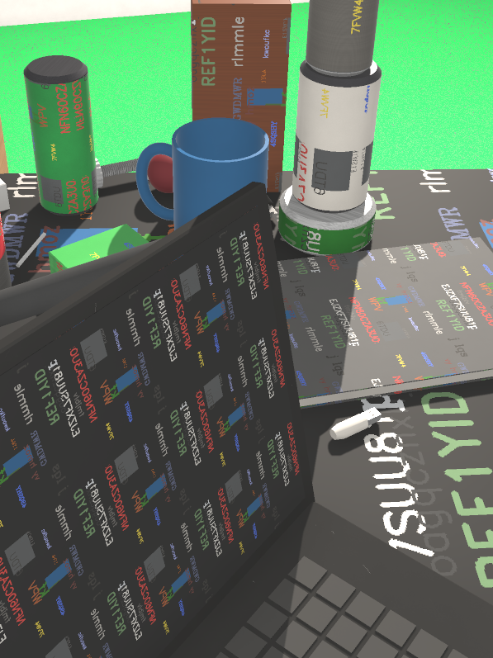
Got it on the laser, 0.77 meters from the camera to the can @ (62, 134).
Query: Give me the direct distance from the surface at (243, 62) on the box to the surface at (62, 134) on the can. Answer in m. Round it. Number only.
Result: 0.17
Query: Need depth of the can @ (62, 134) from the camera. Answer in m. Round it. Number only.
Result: 0.77
